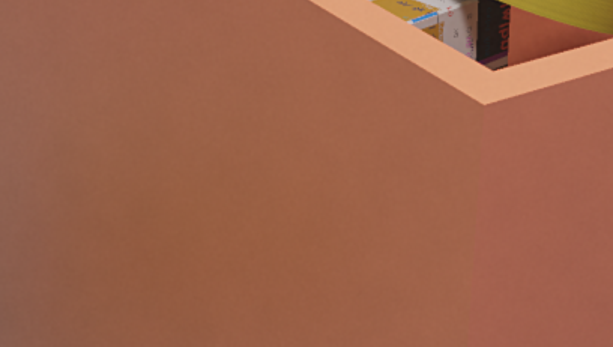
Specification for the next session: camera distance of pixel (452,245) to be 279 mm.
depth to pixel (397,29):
244 mm
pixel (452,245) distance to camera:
236 mm
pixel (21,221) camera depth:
426 mm
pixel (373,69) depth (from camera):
243 mm
